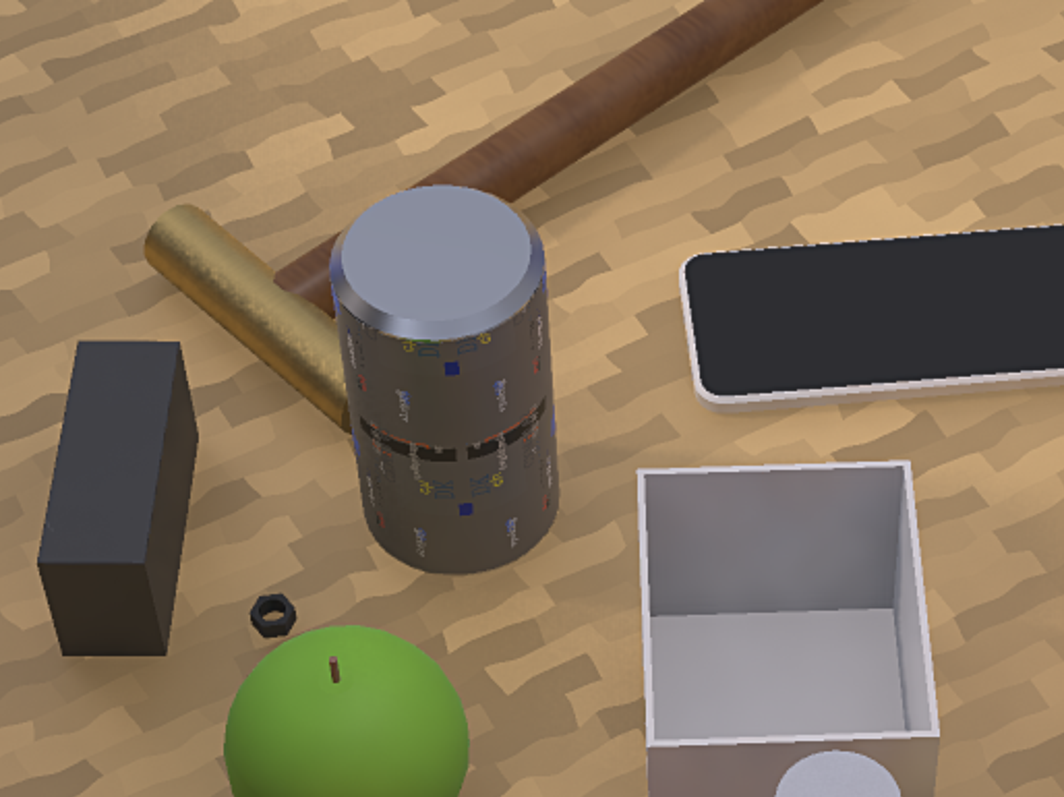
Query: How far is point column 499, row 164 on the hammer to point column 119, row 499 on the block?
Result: around 21.2cm
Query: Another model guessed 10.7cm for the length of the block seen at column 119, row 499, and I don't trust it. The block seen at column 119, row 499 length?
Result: around 10.6cm
